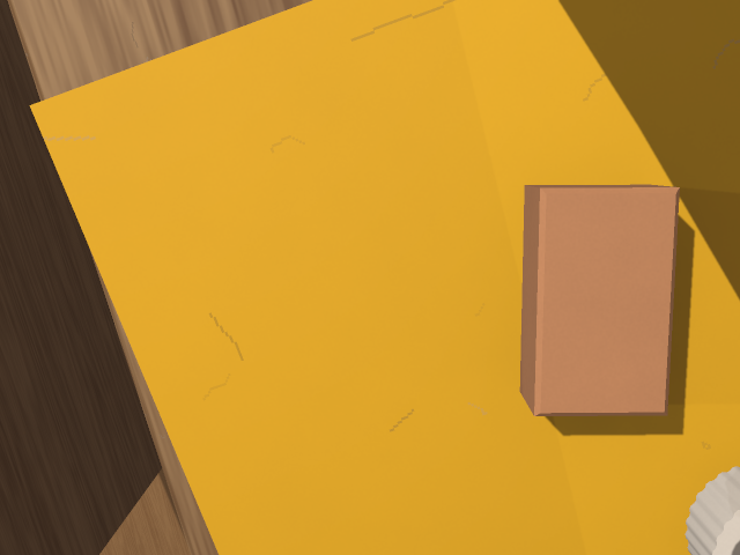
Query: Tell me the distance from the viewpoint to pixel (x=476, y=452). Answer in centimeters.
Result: The depth of pixel (x=476, y=452) is 19.8 cm.
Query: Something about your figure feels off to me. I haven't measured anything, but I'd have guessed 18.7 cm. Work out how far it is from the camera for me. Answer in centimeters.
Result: The depth of pixel (x=476, y=452) is 19.8 cm.
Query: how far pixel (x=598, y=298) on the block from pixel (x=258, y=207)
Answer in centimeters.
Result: From pixel (x=598, y=298) on the block to pixel (x=258, y=207) it is 8.5 cm.
